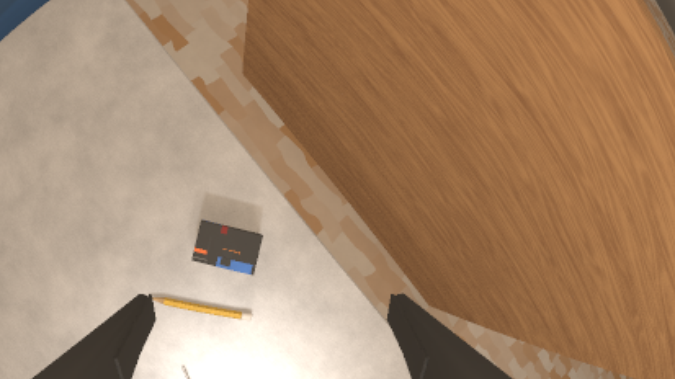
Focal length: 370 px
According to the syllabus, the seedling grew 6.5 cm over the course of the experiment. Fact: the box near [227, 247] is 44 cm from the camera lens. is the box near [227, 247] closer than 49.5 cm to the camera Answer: yes
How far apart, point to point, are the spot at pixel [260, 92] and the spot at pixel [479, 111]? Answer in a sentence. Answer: It comes to 121.6 cm.
